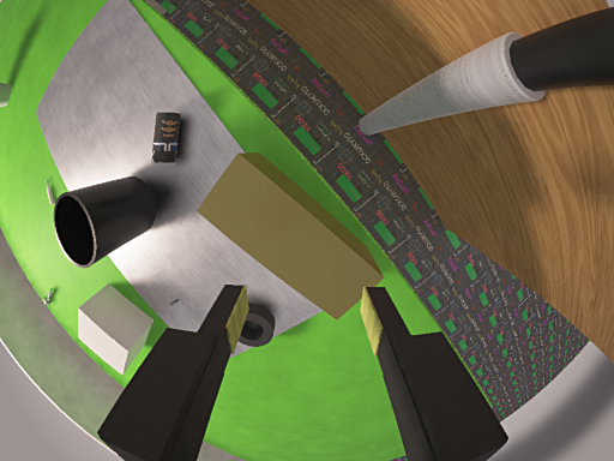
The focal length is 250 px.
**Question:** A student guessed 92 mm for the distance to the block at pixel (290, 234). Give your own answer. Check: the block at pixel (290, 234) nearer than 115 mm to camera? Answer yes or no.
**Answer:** no

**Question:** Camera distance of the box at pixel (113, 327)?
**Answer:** 236 mm

